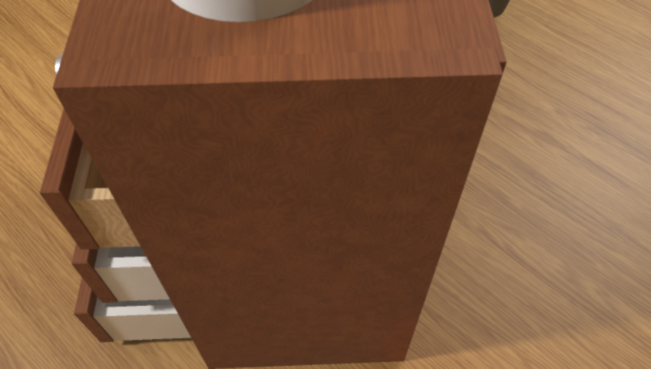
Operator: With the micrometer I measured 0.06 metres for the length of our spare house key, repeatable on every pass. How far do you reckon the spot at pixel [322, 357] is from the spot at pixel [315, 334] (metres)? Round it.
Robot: 0.06 metres
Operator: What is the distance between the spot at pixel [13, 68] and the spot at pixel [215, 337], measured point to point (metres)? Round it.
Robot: 0.51 metres
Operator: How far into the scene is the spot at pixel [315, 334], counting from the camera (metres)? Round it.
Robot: 0.48 metres
